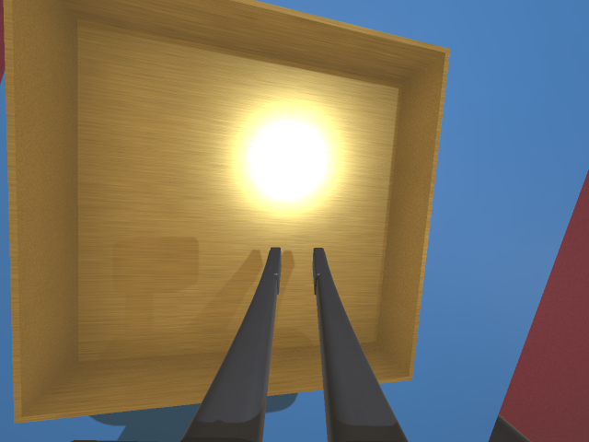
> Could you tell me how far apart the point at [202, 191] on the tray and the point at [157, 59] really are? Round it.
Going straight from the point at [202, 191] on the tray to the point at [157, 59] covers 0.1m.
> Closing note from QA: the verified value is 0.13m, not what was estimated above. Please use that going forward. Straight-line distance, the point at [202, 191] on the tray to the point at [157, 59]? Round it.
Measured point to point, the point at [202, 191] on the tray and the point at [157, 59] are 0.13m apart.
